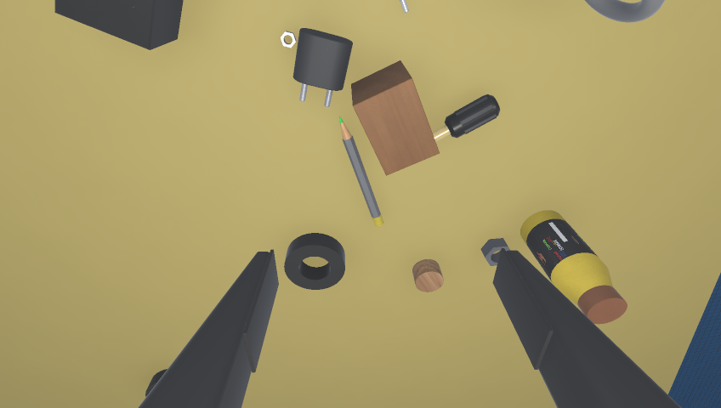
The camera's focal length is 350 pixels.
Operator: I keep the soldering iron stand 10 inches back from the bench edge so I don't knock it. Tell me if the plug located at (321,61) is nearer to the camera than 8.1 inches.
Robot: no
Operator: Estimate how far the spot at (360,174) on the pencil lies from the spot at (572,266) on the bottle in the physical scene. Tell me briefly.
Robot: 7.6 inches
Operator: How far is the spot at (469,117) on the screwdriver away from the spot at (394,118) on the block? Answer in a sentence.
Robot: It's about 2.9 inches.
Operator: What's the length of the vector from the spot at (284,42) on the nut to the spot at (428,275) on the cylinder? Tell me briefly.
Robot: approx 10 inches
